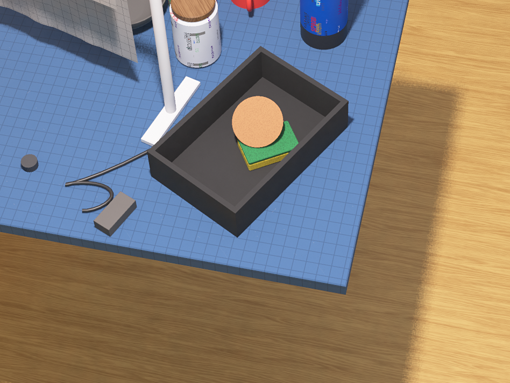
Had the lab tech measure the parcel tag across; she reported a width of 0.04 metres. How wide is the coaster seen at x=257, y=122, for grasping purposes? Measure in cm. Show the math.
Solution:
Depth ≈ 239.0 cm
Opposite edges: (239, 139), (275, 103)
Apparent span = √((275 - 239)² + (139 - 103)²) = 51 px
Focal length ≈ 1370 px
True span = depth × apparent span / focal length = 239.0 × 51 / 1370 = 8.9 cm
